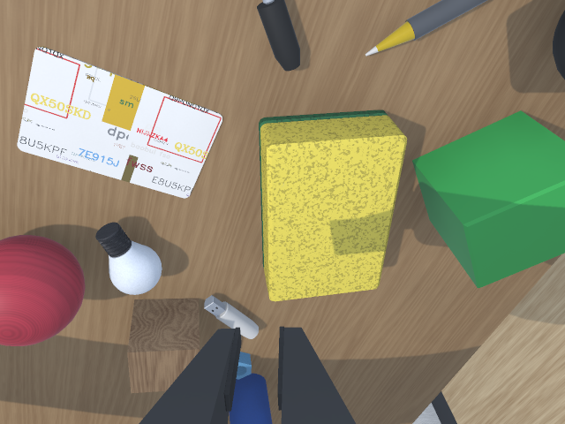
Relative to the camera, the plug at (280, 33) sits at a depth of 0.191 m.
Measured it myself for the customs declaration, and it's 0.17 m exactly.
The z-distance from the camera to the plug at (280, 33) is 0.17 m.
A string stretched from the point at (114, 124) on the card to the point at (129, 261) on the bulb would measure 0.065 m.
